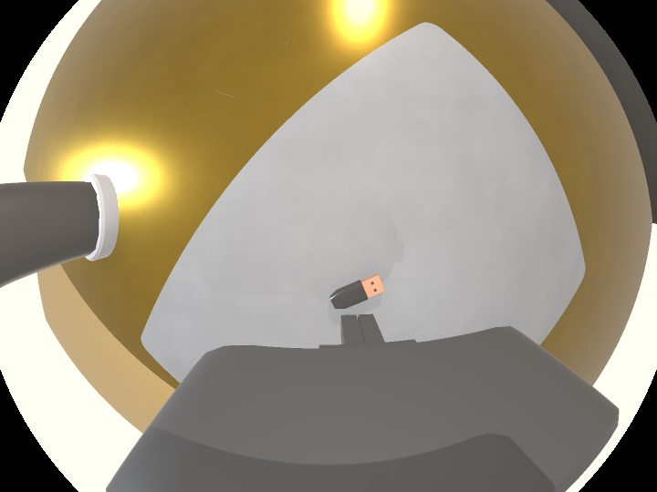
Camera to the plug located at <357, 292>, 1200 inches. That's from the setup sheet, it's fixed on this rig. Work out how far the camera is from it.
I think there's been a mix-up: it looks like 5.3 inches, not 1200 inches.
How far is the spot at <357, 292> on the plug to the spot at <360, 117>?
4.5 inches
